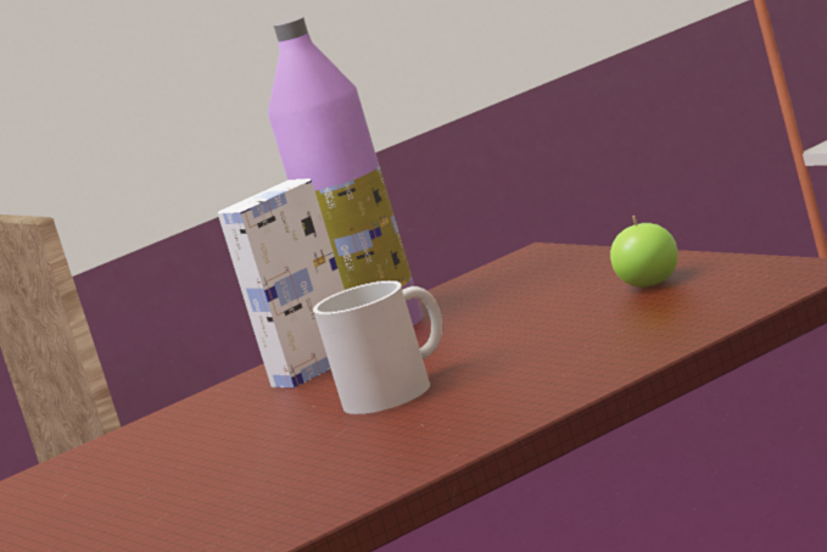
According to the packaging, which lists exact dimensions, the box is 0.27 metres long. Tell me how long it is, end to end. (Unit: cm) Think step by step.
Physical size ~ 27.0 cm (given)
So the length is 27.0 cm.
